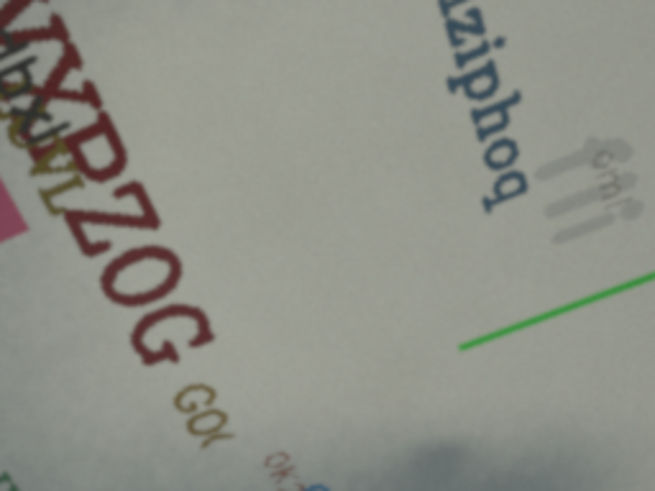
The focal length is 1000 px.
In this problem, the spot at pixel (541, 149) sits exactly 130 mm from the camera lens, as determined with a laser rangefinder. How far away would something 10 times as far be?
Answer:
1300 mm.
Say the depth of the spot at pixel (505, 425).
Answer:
150 mm.
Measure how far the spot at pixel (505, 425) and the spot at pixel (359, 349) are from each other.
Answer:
26 mm.
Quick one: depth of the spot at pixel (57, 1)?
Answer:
106 mm.
